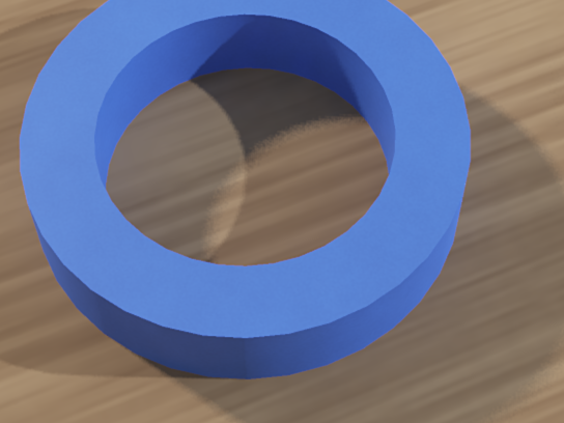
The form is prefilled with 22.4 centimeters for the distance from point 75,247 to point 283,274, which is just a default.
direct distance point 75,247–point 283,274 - 5.1 centimeters
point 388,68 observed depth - 35.6 centimeters
